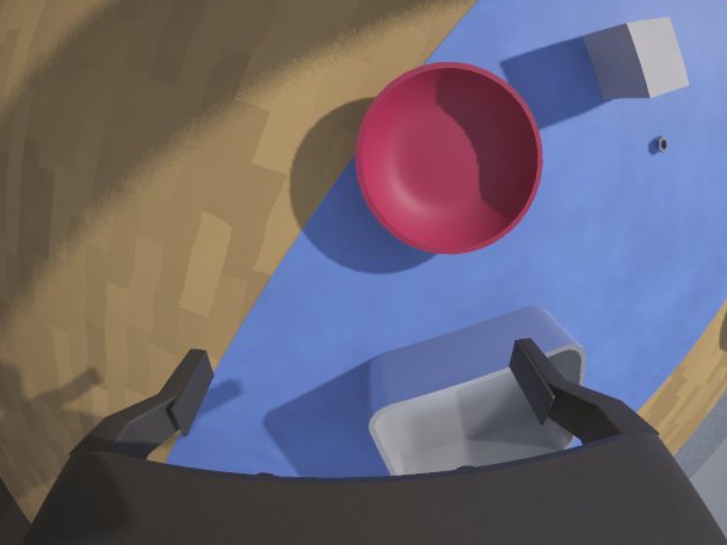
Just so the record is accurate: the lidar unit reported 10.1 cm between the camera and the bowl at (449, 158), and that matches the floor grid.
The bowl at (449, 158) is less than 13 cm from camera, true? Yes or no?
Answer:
Yes
